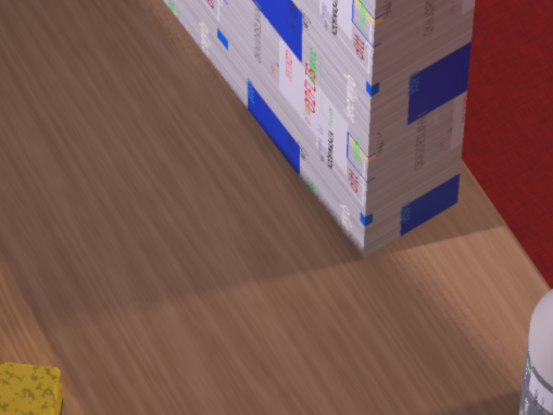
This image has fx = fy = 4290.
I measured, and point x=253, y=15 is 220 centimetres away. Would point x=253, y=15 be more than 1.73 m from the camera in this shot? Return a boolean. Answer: True
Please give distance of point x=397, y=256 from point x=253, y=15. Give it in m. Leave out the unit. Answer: 0.15
